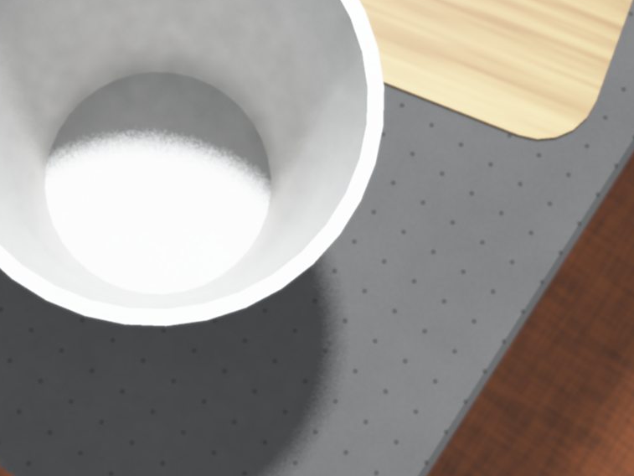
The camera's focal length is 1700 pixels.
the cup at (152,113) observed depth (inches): 16.6
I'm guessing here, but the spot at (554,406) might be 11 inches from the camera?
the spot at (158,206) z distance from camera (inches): 16.5
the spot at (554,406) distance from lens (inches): 51.7
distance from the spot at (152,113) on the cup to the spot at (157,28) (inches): 1.2
